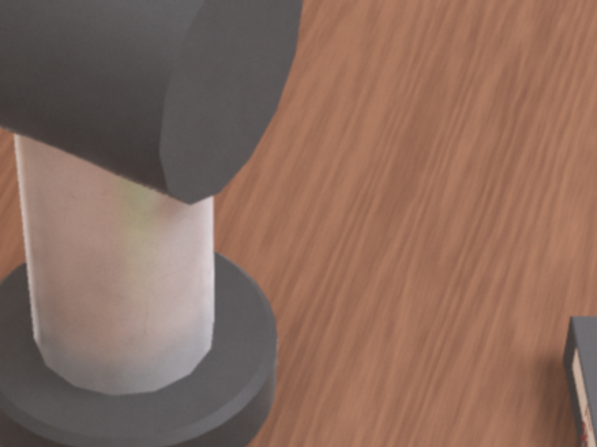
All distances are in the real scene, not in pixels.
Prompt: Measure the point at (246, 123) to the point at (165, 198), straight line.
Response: Around 4.3 cm

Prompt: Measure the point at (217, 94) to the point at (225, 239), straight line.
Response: Around 23.6 cm

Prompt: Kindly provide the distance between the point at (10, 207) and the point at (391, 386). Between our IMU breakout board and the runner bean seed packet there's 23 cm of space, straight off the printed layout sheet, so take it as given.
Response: Around 21.5 cm

